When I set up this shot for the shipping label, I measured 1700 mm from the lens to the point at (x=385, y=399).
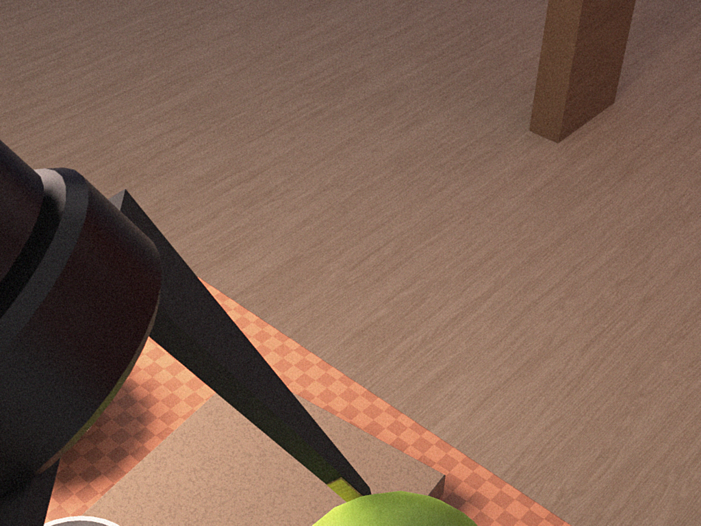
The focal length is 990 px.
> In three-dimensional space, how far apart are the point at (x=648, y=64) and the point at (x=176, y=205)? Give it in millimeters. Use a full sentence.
The point at (x=648, y=64) and the point at (x=176, y=205) are 1327 mm apart.
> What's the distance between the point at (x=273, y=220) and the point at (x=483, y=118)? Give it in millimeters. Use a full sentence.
The distance from the point at (x=273, y=220) to the point at (x=483, y=118) is 637 mm.
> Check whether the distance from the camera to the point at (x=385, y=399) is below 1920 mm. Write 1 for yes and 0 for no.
1
